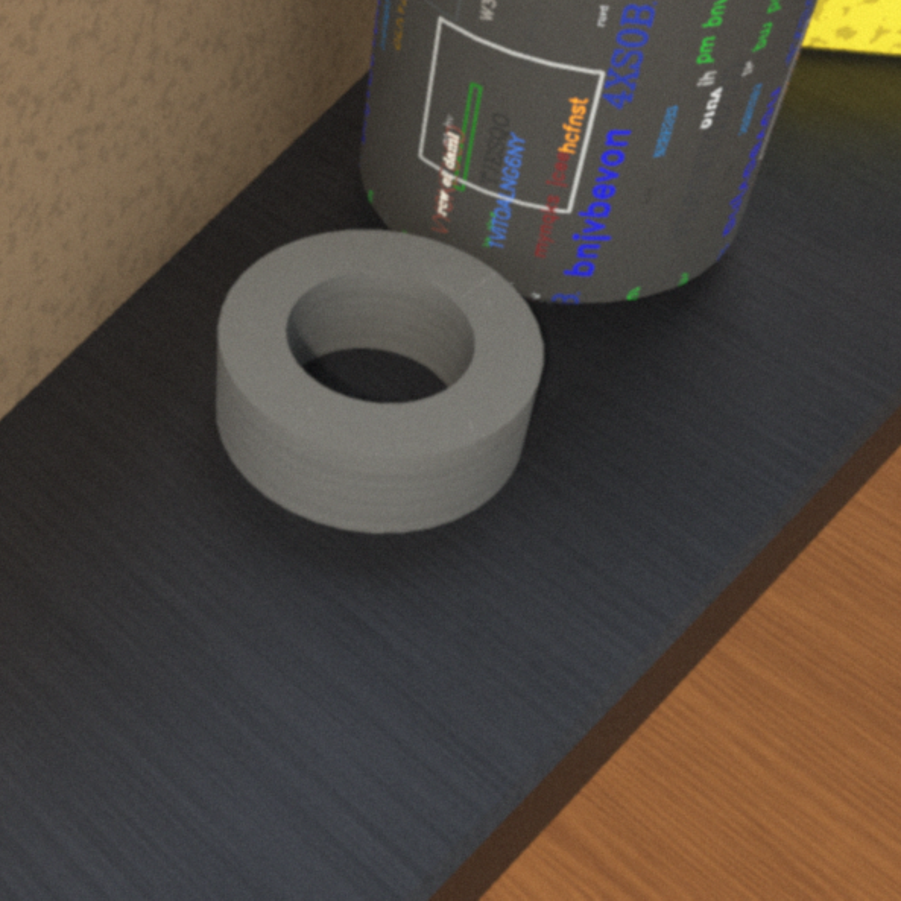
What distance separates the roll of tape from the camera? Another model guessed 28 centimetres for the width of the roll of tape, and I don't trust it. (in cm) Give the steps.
Real span ≈ 5.2 cm
Opposite edges: (218, 376), (537, 386)
Span in the image = sqrt((537 - 218)^2 + (386 - 376)^2) = 319 px
Focal length ≈ 1480 px
Distance from the camera = focal length * real span / span in the image = 1480 * 5.2 / 319 = 24.1 cm
